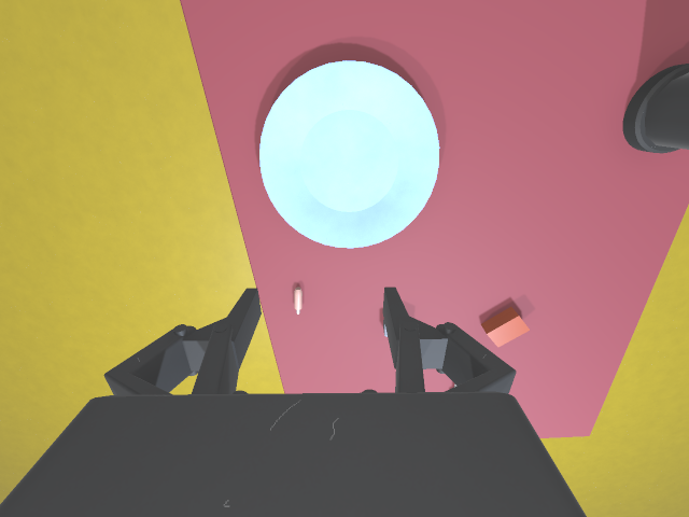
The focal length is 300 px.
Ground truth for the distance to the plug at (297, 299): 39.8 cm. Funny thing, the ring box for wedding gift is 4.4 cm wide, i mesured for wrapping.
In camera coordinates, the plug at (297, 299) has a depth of 39.8 cm.
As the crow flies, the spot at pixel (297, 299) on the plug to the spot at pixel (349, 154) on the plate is 19.5 cm.
